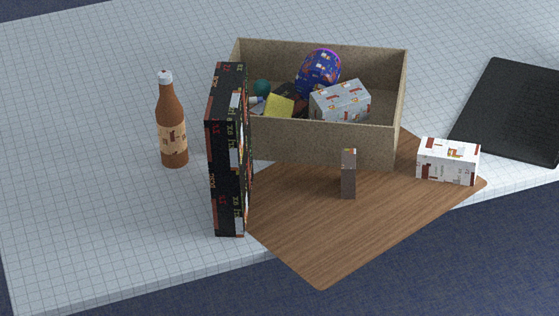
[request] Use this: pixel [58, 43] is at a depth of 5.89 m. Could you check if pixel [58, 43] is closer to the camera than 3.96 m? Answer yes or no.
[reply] no
